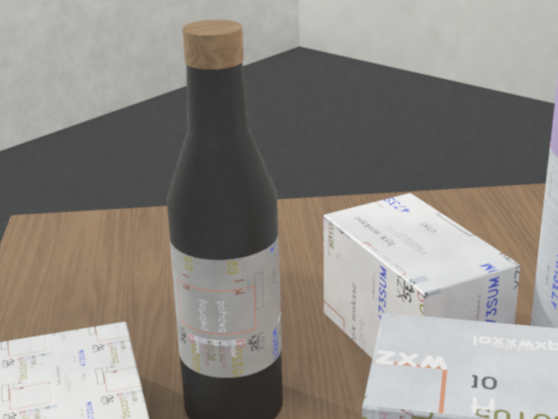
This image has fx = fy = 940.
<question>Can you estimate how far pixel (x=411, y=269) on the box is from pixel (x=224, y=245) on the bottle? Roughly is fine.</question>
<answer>0.13 metres</answer>
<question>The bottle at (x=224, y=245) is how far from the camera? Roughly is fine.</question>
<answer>0.49 metres</answer>
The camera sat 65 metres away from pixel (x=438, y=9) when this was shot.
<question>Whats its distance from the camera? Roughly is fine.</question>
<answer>About 3.39 metres, going by the photo. Is 65 metres a typo?</answer>
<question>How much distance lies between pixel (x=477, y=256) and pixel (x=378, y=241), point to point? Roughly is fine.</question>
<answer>0.06 metres</answer>
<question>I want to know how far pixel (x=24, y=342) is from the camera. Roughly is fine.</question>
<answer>0.57 metres</answer>
